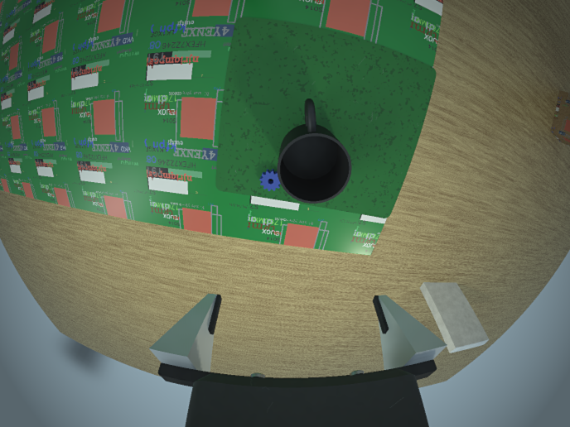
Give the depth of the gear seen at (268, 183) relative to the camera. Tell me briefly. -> It's 0.338 metres away.
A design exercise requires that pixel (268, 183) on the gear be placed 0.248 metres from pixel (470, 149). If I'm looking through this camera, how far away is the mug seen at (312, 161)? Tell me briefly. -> 0.327 metres.
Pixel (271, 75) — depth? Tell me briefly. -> The camera is 0.271 metres from pixel (271, 75).
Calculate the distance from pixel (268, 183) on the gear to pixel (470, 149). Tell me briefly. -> My estimate is 1.504 metres.
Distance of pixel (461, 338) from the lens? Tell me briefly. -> The camera is 1.201 metres from pixel (461, 338).
